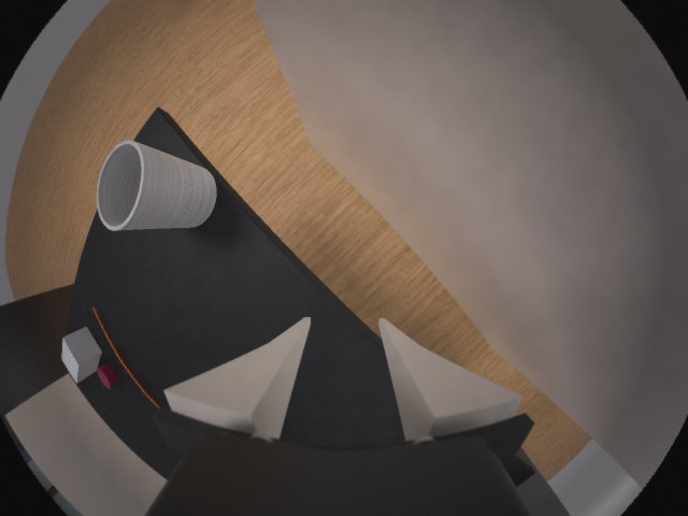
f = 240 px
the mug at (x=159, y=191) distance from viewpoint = 12.9 cm.
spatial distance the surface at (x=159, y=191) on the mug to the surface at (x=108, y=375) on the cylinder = 40.7 cm.
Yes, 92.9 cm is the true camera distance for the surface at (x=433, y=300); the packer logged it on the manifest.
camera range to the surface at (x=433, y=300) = 92.9 cm.
